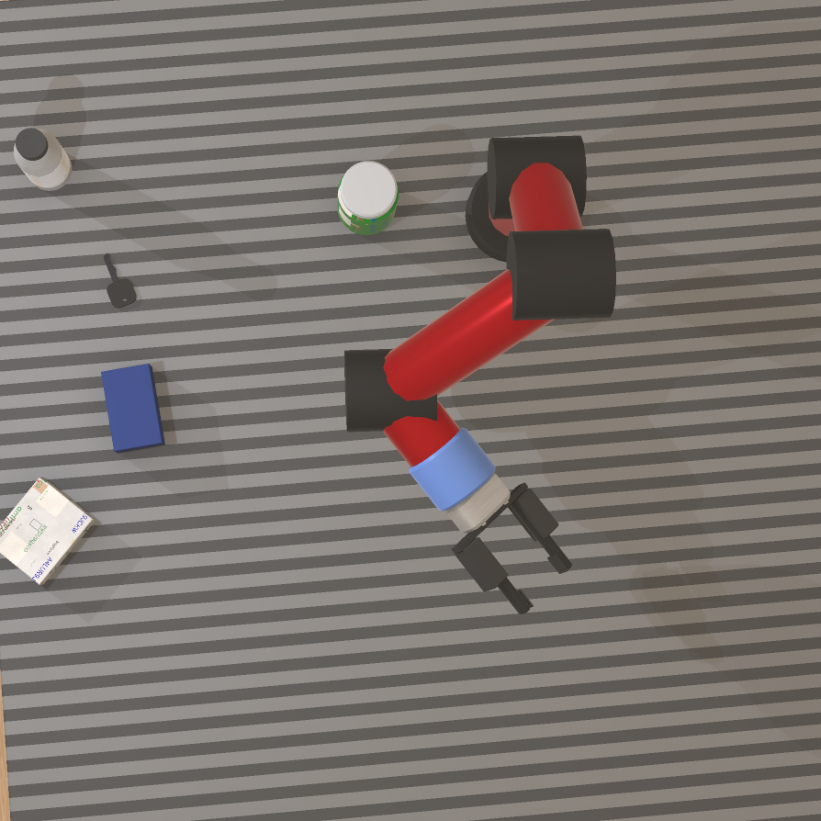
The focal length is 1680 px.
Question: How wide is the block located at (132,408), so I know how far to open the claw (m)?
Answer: about 0.05m

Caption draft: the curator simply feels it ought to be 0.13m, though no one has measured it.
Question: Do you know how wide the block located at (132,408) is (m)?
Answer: about 0.05m

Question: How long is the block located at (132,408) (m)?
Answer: about 0.08m

